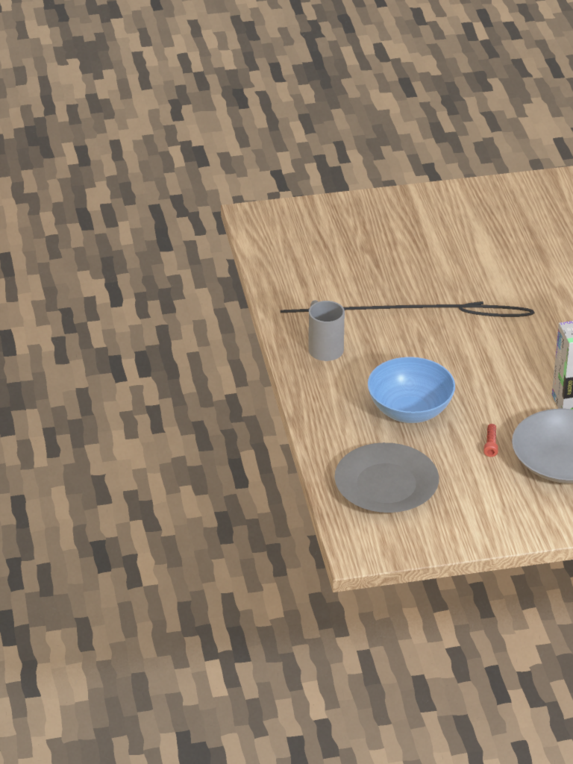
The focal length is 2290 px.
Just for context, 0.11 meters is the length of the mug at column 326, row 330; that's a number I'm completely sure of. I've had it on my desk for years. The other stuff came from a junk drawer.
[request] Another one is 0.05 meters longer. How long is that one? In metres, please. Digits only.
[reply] 0.16
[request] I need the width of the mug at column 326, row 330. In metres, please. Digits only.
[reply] 0.06
